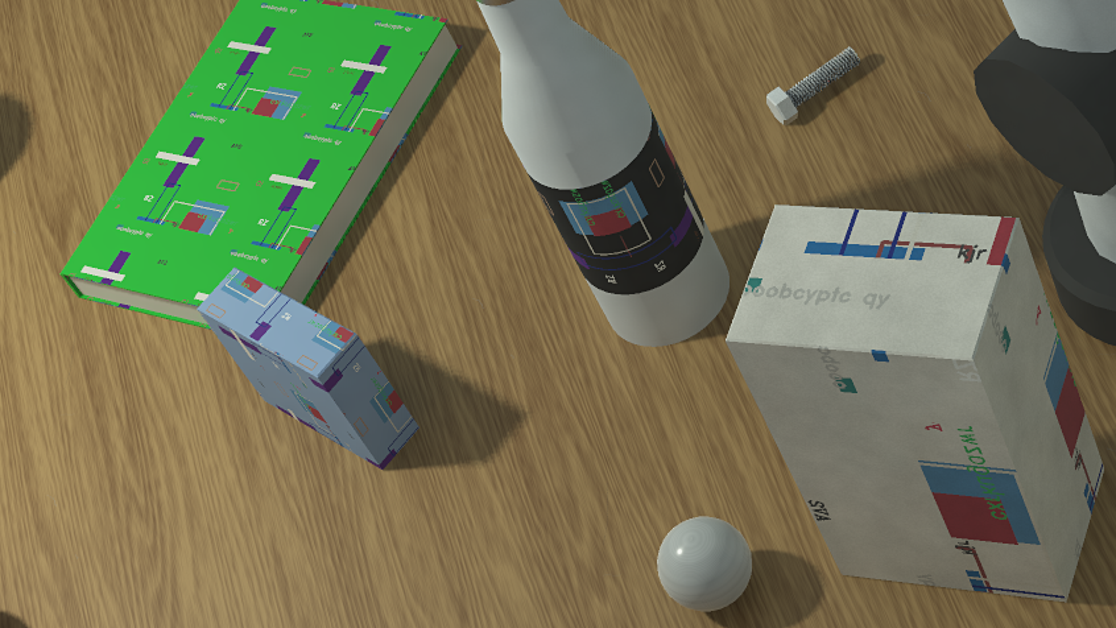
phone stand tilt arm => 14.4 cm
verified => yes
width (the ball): 3.9 cm
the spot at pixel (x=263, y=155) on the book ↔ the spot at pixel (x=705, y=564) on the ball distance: 38.5 cm
